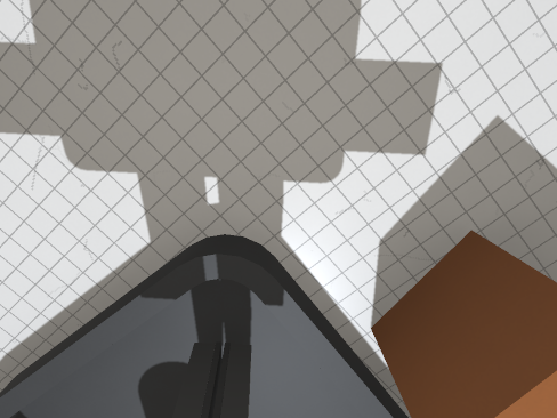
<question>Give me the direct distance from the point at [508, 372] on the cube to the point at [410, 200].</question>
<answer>About 4.9 cm</answer>
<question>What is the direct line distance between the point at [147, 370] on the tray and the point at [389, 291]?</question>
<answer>About 9 cm</answer>
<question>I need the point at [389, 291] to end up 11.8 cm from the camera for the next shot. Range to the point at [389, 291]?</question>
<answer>About 11.2 cm</answer>
